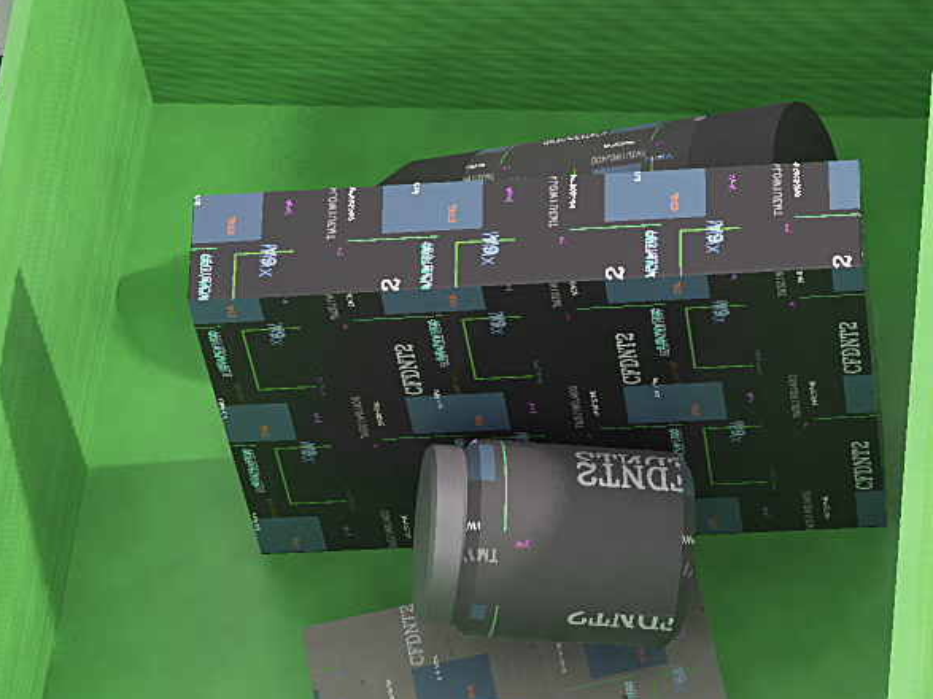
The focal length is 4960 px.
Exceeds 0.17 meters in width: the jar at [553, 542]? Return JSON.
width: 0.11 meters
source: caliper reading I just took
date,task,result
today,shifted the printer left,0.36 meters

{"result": false}

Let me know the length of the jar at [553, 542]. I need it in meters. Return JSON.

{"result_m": 0.16}

